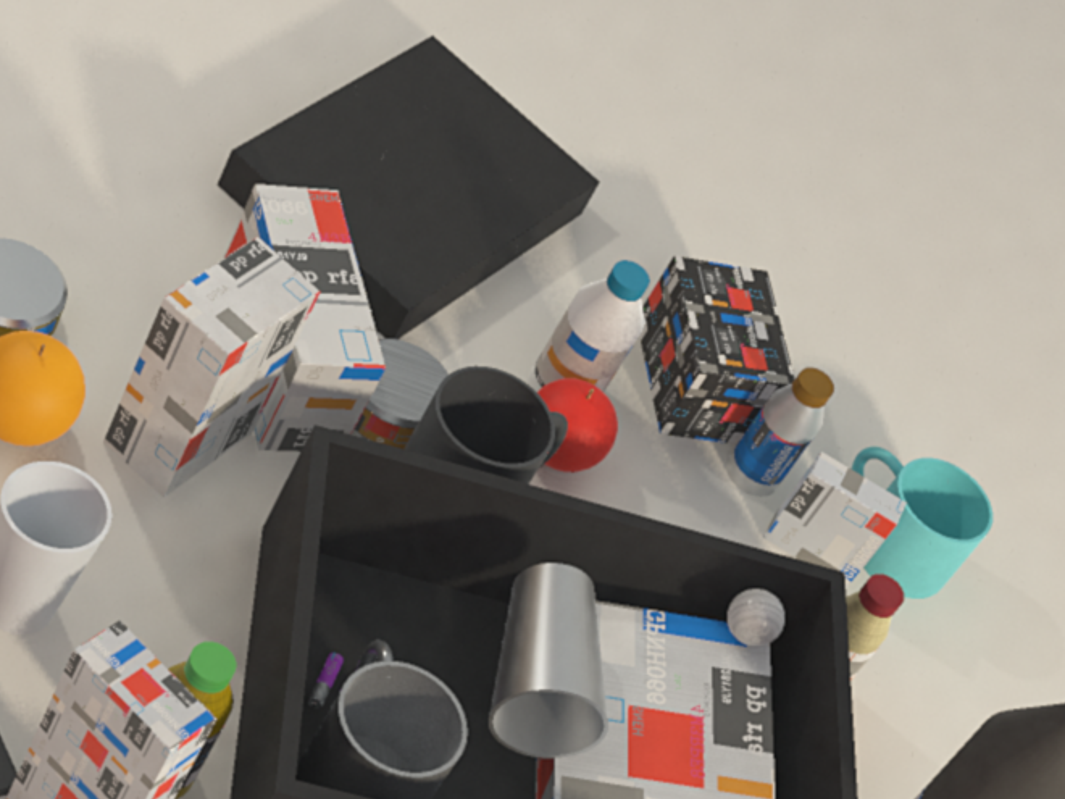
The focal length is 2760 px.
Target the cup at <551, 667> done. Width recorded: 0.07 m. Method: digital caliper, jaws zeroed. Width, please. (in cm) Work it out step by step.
Real span = 7.0 cm (your figure)
There's nothing to calculate: the width is 7.0 cm.
